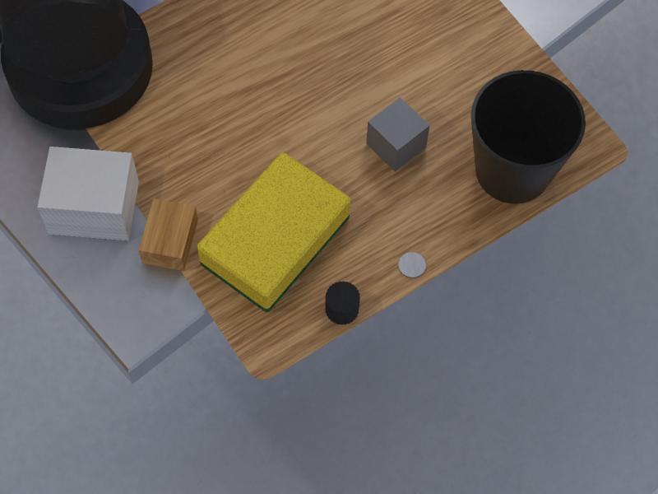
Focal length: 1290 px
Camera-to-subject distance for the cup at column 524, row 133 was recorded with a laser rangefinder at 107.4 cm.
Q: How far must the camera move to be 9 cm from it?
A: 98.4 cm
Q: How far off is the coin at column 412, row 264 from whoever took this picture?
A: 103.3 cm
